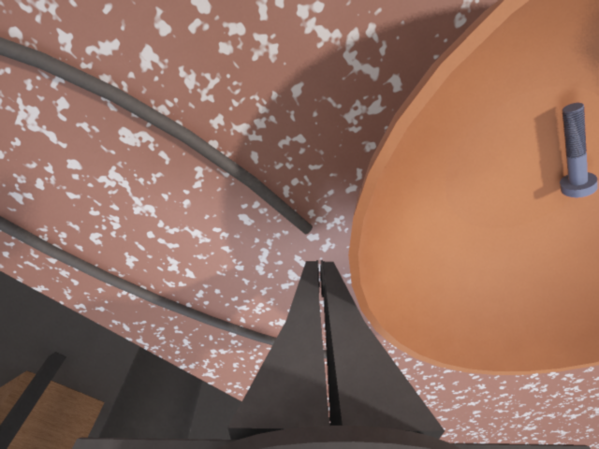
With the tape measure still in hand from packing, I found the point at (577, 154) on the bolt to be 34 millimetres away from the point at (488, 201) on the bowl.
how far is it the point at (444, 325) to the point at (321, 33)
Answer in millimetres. 133 millimetres
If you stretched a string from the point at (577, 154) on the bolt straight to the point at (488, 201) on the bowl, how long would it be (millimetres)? 34 millimetres
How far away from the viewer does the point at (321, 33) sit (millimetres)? 103 millimetres
